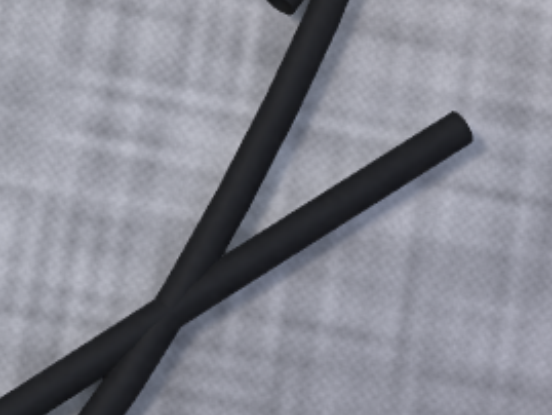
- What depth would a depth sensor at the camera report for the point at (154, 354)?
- 0.529 metres
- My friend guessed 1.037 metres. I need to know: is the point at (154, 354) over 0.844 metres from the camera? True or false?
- false
